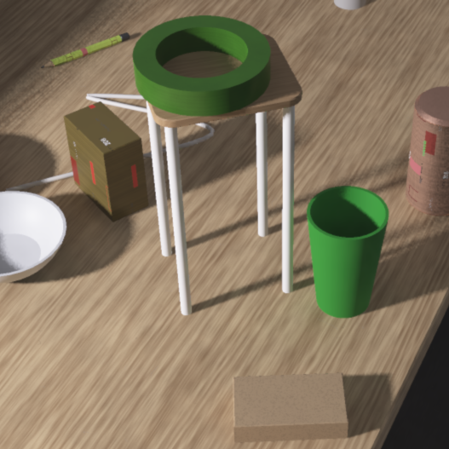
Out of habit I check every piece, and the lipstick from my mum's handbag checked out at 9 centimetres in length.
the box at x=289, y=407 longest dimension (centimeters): 9.4
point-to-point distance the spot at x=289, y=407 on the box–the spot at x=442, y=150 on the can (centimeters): 31.4
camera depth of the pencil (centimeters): 134.7
